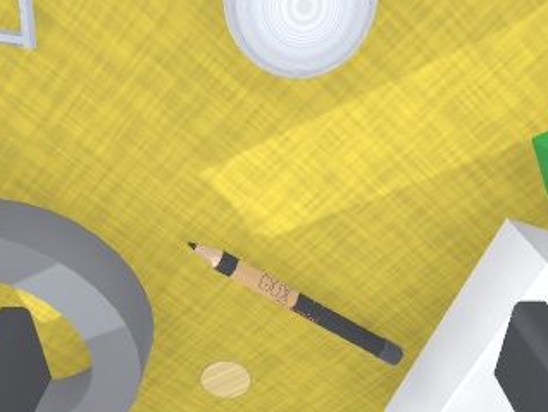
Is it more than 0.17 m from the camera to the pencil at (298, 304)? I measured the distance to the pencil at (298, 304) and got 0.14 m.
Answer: No.
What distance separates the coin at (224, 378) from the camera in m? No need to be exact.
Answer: That's 0.16 m.
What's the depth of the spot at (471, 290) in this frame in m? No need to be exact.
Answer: The depth is 0.14 m.
